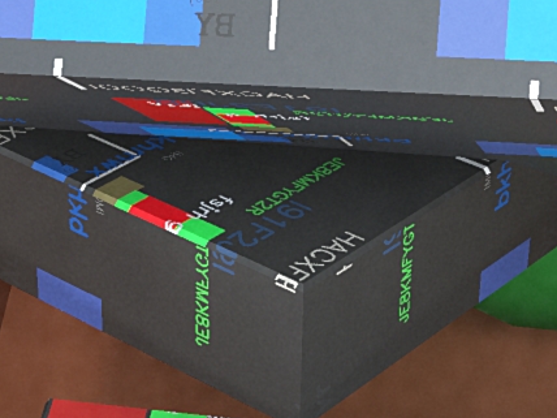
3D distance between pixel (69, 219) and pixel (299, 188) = 38 mm.
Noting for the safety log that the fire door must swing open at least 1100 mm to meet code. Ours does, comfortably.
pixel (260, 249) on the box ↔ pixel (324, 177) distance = 25 mm.
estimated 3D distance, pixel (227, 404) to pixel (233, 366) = 111 mm.
